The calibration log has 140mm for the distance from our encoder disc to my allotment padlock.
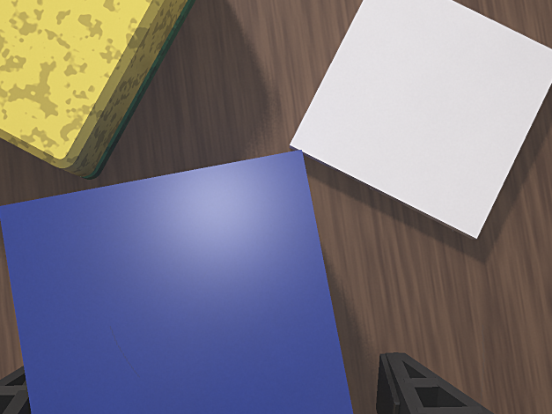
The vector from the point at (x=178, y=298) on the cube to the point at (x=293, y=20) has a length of 100mm.
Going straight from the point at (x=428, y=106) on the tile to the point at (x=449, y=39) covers 20mm.
